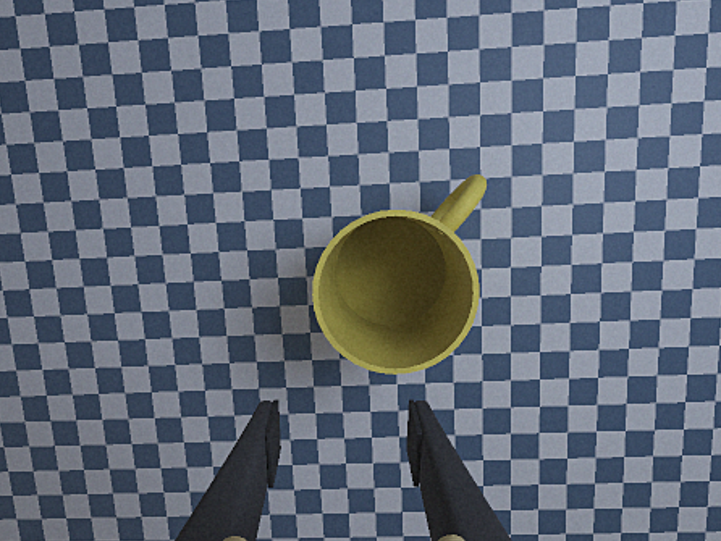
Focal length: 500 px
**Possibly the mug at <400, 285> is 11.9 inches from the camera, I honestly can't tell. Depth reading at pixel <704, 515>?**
about 14.4 inches

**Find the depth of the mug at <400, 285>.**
about 13.9 inches

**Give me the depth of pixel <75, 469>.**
about 15 inches

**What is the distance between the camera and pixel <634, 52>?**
about 13.2 inches

